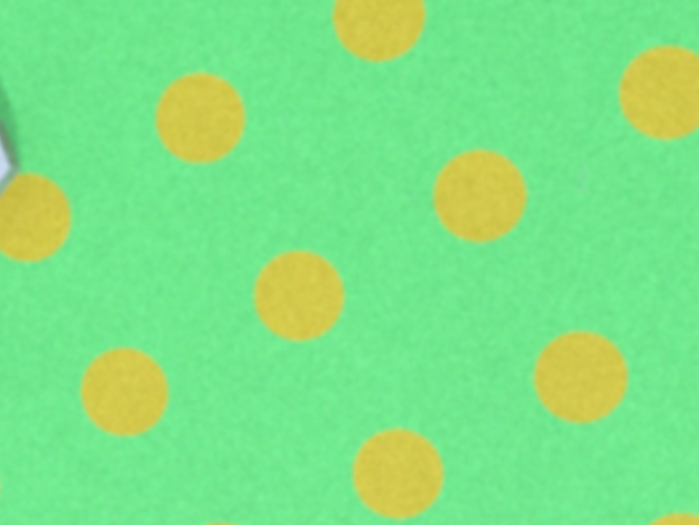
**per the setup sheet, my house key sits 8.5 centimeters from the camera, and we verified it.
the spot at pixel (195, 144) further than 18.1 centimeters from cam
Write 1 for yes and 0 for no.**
1

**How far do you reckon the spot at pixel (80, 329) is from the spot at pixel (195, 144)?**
3.8 centimeters.

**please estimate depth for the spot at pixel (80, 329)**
27.2 centimeters.

